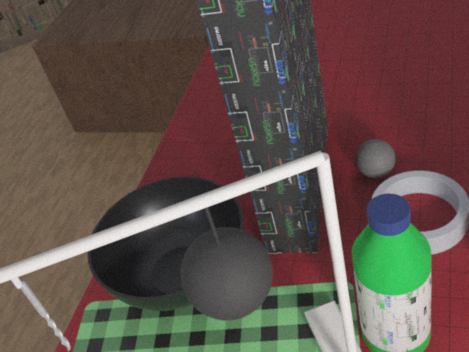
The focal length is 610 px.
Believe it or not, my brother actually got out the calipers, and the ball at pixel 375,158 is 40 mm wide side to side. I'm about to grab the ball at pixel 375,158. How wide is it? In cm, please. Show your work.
Real size = 4.0 cm (from the question)
There's nothing to calculate: the width is 4.0 cm.
